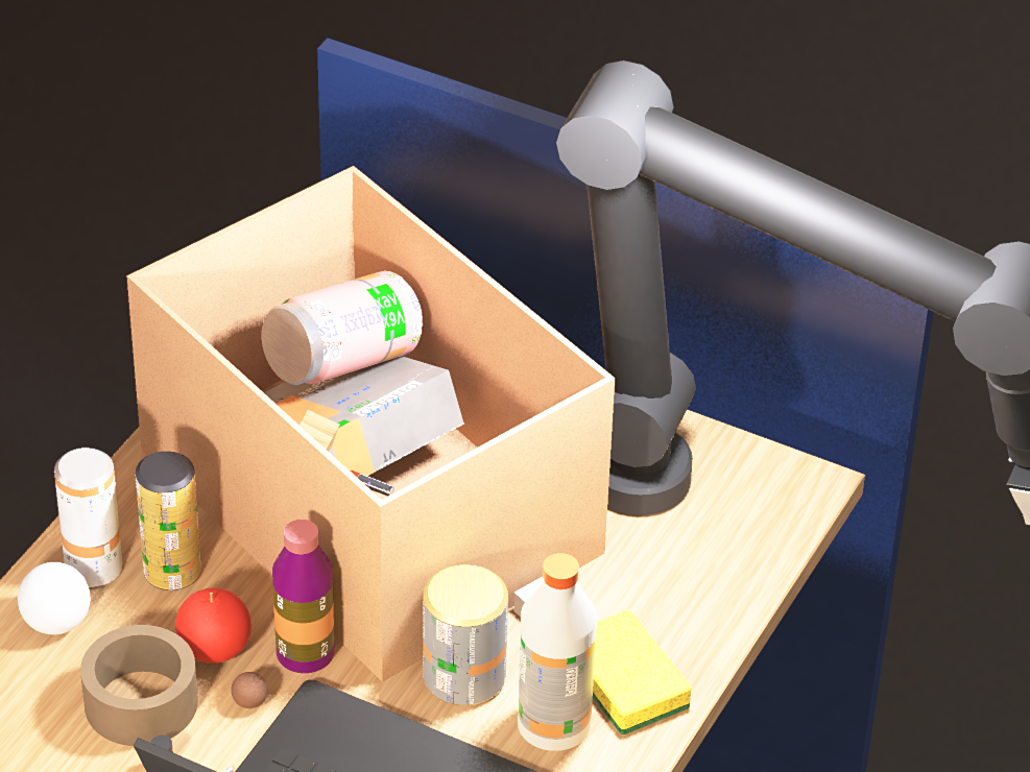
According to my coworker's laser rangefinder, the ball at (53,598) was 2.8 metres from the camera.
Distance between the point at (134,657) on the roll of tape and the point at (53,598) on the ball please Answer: 0.09 metres
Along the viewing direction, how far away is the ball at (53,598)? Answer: 2.8 metres
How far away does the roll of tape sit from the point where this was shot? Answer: 2.8 metres
